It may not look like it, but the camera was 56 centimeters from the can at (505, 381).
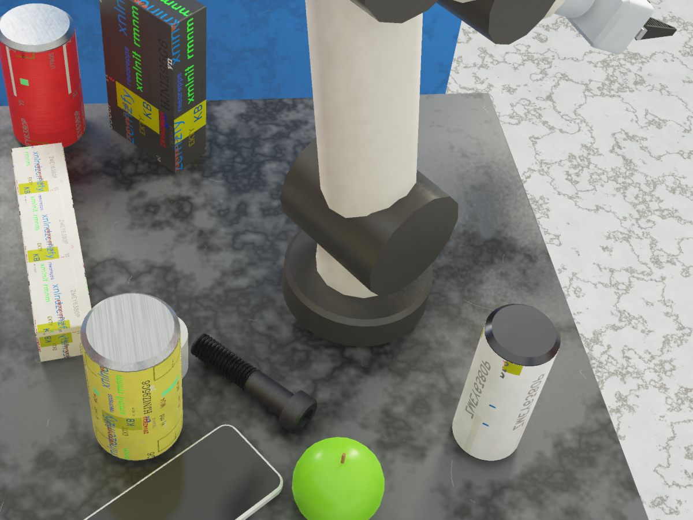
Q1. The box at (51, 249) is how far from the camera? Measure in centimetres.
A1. 65.6

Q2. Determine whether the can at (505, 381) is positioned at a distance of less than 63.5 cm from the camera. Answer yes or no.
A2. Yes

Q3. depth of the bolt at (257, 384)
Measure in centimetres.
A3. 62

